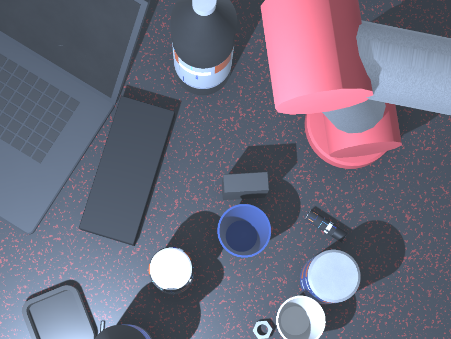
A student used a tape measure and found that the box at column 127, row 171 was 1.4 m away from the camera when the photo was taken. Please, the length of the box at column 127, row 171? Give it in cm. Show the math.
Distance = 140.0 cm (as stated)
Edges: (106, 237), (148, 103)
Span in the image = √((148 - 106)² + (237 - 103)²) = 140 px
Focal length ≈ 940 px
Actual span = distance · span in the image / focal length = 140.0 · 140 / 940 = 20.9 cm
